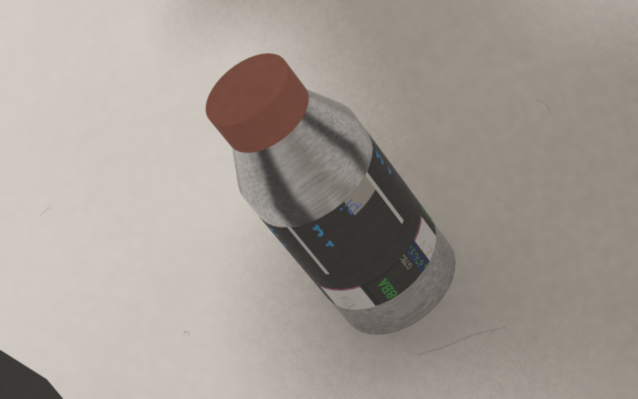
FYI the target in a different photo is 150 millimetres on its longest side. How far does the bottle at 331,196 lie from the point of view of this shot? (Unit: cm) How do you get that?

Physical size ≈ 10.8 cm
Edge pixels: (228, 70), (428, 313)
Size in the image = √((428 - 228)² + (313 - 70)²) = 315 px
Focal length ≈ 1620 px
Distance from the camera = focal length · physical size / size in the image = 1620 · 10.8 / 315 = 55.5 cm
